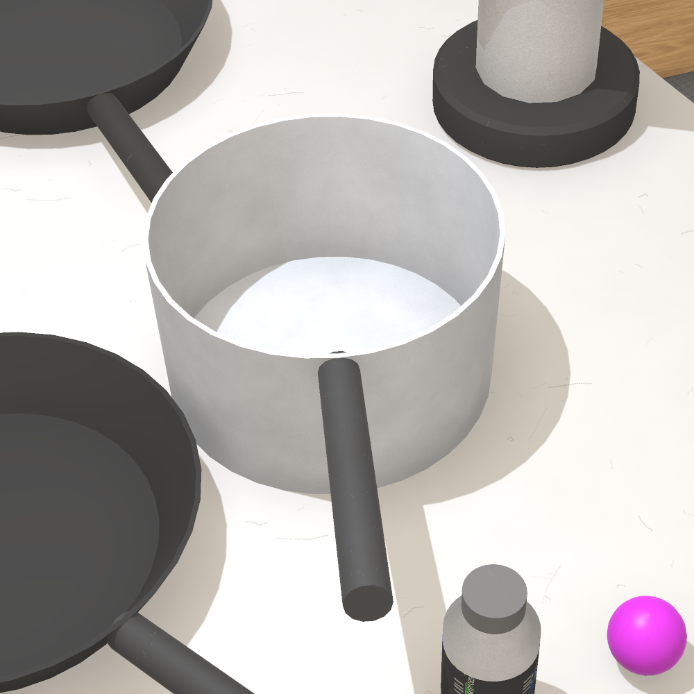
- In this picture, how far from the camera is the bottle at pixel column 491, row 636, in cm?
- 74.8 cm from the camera.
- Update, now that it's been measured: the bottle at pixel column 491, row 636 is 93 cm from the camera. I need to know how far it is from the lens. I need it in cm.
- 93 cm.
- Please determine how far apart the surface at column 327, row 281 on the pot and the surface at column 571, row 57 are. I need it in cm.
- Straight line: 28 cm.
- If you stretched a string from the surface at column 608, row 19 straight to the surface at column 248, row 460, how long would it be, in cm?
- I get 162.7 cm.
